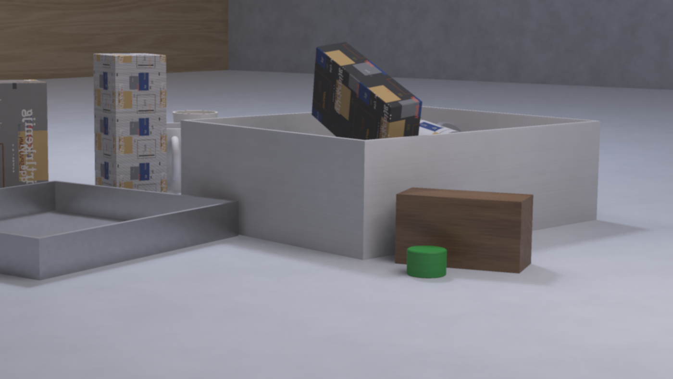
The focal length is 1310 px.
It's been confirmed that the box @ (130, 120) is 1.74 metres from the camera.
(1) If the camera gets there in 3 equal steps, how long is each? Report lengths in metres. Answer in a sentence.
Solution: That comes to 0.58 metres.
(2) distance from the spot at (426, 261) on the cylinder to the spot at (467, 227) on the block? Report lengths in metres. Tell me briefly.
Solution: Straight line: 0.07 metres.
